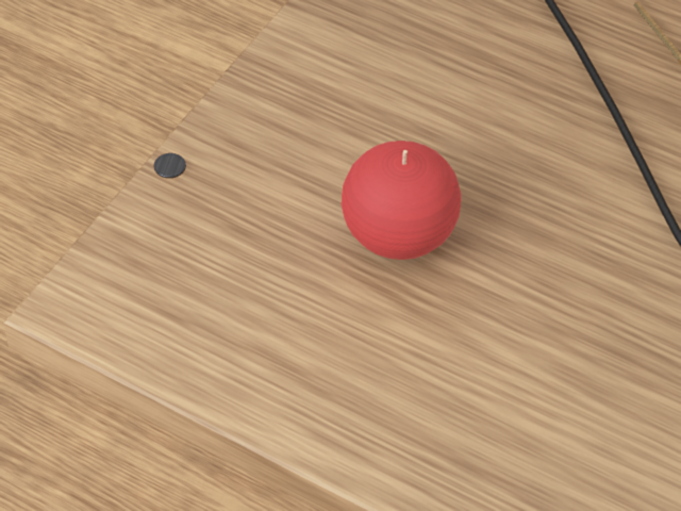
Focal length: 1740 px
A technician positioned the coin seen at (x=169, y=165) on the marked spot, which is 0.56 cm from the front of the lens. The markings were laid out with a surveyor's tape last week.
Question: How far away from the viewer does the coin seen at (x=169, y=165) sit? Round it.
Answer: Roughly 113 cm. The 0.56 cm figure must have the wrong number or unit.

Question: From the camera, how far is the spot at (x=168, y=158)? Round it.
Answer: Around 114 cm

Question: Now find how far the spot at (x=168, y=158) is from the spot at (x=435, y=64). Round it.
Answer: Around 20 cm

